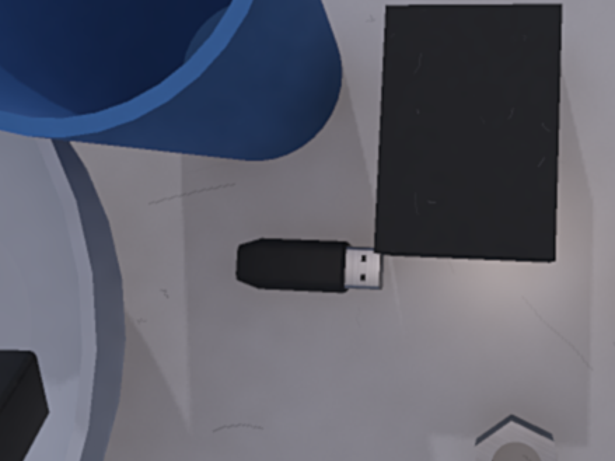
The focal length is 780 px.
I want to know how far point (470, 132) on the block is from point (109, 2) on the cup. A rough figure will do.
About 0.09 m.
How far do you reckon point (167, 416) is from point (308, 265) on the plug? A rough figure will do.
About 0.06 m.
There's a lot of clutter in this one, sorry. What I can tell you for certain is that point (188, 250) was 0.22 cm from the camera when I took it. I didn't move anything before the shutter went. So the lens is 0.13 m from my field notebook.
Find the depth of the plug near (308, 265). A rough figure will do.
About 0.2 m.
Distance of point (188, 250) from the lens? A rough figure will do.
0.22 cm can't be right. It looks like about 0.22 m.
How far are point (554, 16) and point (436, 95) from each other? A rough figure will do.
About 0.03 m.
